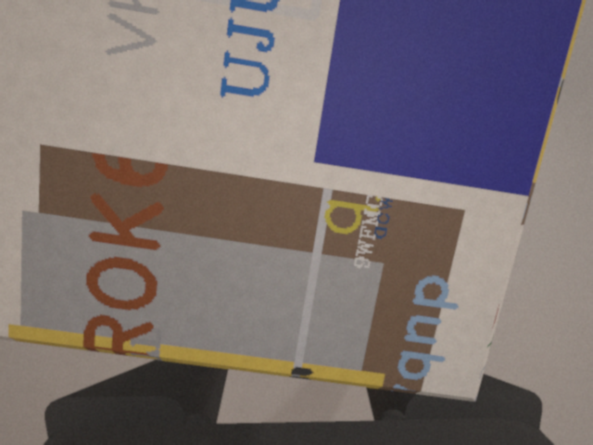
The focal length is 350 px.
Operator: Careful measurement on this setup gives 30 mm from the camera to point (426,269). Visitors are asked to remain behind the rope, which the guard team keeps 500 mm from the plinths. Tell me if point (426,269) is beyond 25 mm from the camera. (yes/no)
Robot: Yes.
